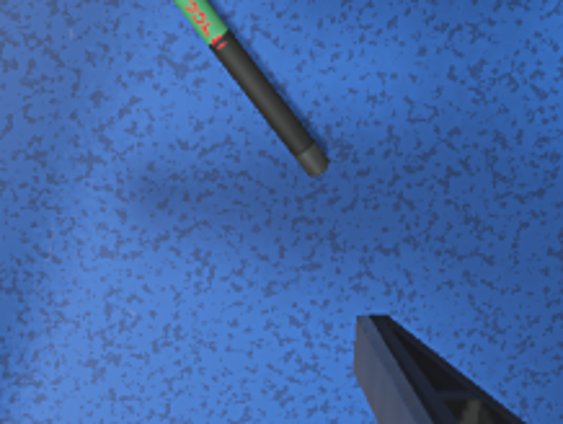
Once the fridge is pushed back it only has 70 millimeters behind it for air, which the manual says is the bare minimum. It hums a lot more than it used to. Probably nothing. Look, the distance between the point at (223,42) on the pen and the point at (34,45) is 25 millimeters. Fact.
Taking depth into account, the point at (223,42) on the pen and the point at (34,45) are 25 millimeters apart.
